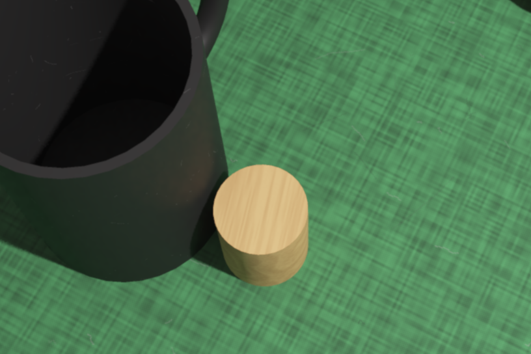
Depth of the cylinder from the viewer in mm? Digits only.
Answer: 329
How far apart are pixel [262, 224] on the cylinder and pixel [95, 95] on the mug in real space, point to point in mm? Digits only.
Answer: 87
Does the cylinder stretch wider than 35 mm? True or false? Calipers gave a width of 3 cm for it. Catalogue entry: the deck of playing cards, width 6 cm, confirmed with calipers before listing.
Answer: false
